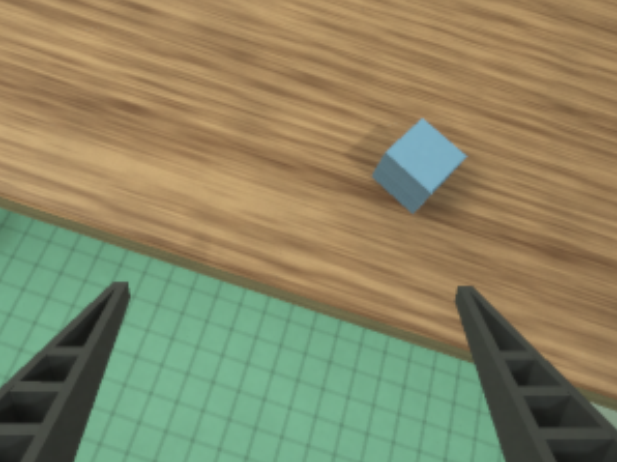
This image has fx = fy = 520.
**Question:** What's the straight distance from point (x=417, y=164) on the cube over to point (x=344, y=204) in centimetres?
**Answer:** 4.7

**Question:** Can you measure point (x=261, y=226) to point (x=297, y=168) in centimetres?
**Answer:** 4.1

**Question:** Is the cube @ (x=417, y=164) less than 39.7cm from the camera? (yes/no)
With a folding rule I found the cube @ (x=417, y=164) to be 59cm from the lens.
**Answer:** No.

